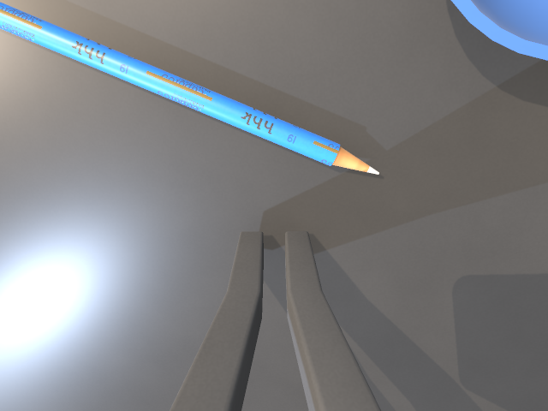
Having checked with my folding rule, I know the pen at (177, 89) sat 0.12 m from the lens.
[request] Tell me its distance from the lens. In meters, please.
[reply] 0.12 m
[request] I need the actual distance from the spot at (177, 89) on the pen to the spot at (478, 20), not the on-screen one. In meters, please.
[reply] 0.084 m
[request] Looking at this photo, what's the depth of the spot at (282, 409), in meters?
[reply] 0.176 m
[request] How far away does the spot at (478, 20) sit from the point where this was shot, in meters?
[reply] 0.092 m
